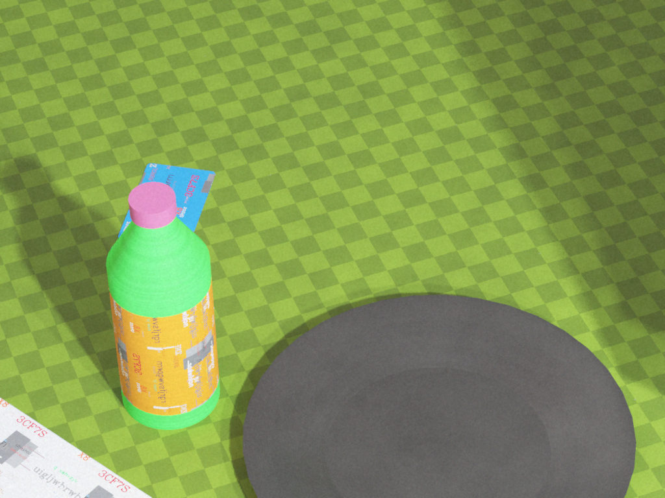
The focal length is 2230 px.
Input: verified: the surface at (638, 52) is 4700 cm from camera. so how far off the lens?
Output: 4700 cm can't be right. It looks like about 180 cm.
